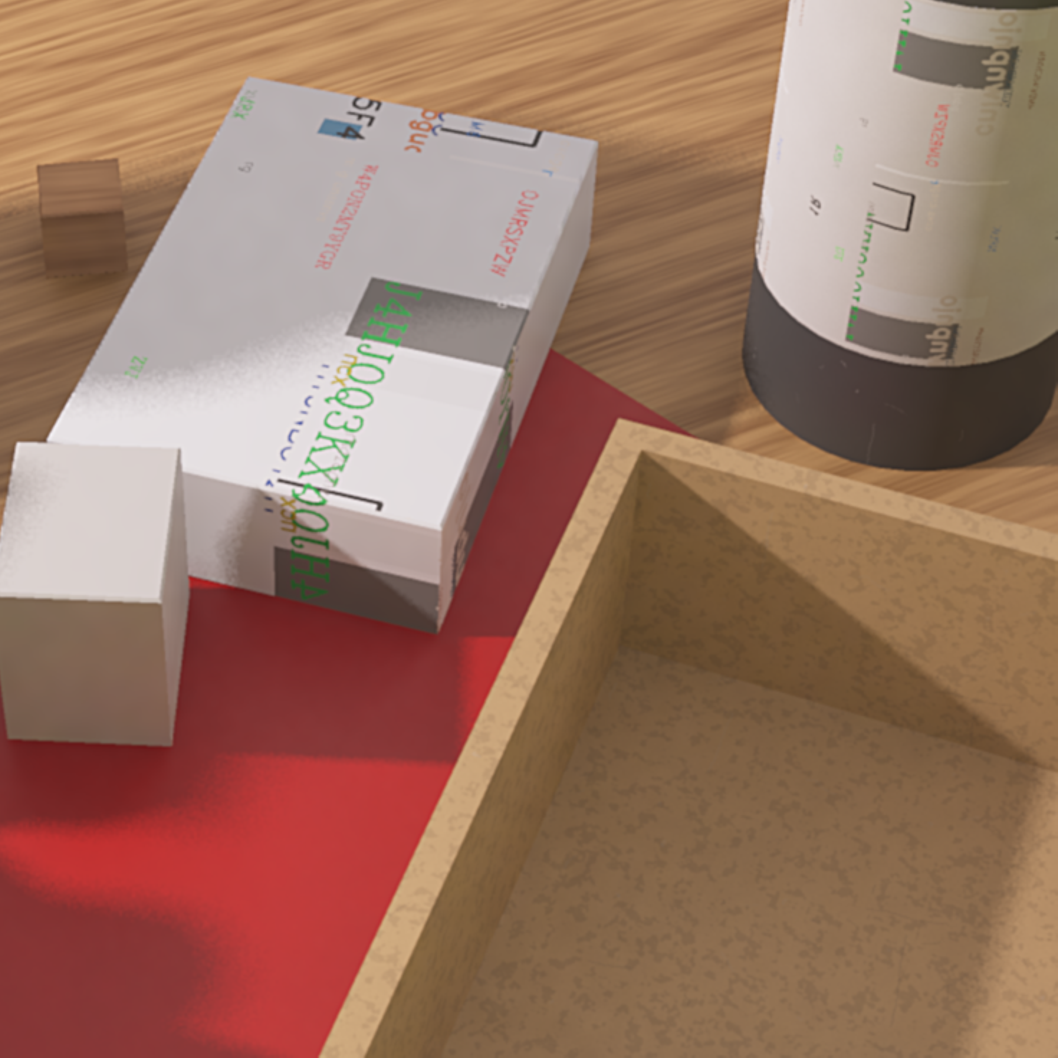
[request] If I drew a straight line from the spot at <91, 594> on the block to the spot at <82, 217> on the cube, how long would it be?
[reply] 7.3 in.
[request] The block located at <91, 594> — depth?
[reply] 26.5 in.
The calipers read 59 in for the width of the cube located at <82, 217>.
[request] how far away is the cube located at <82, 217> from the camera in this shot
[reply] 32.5 in.
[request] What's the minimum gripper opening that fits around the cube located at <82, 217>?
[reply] Roughly 1 in. The 59 in figure must have the wrong number or unit.
